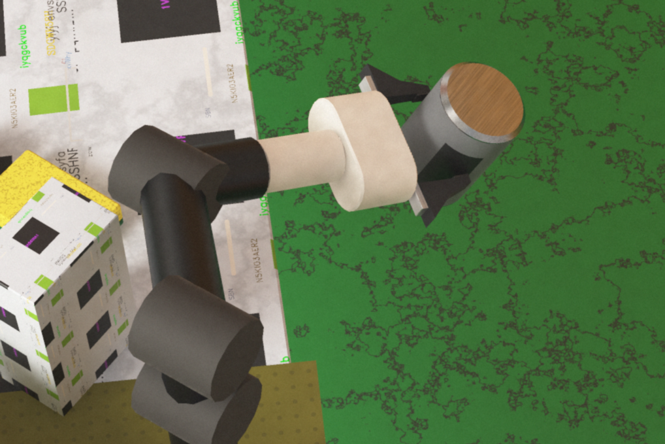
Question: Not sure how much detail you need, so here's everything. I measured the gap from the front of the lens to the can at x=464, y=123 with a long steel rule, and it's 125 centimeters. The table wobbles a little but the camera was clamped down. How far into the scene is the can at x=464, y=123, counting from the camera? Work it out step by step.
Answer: Depth = 125.0 cm (your figure)
So the depth is 125.0 cm.
